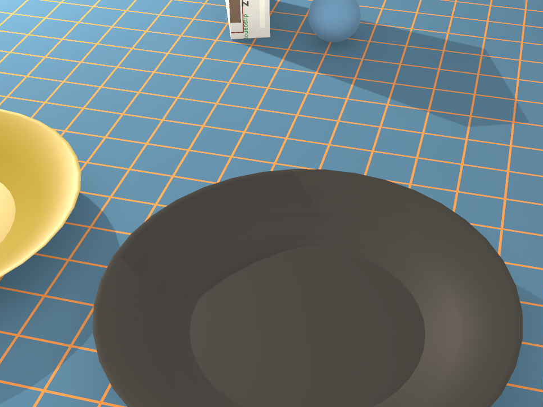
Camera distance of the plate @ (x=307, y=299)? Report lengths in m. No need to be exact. Estimated at 0.45 m.
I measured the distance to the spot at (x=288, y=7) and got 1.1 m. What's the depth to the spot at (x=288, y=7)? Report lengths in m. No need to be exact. Depth: 1.1 m.
